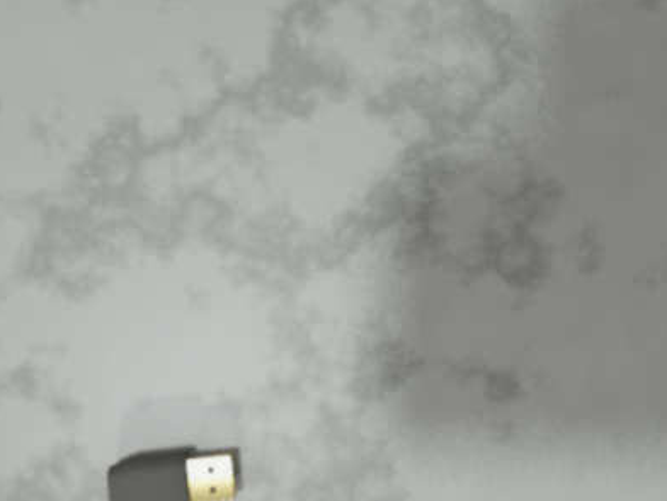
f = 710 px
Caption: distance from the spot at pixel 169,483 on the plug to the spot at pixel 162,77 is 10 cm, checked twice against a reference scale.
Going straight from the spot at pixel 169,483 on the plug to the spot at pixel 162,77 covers 10 cm.
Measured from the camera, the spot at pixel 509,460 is 17.6 cm away.
